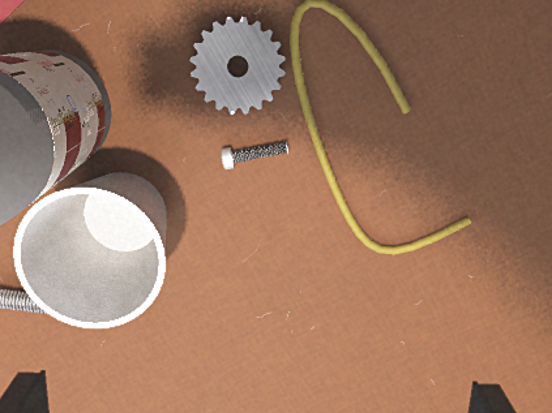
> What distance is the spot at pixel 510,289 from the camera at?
15.8 inches
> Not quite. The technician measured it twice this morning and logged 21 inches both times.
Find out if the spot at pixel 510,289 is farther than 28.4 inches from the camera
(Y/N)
N
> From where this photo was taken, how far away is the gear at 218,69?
18.3 inches
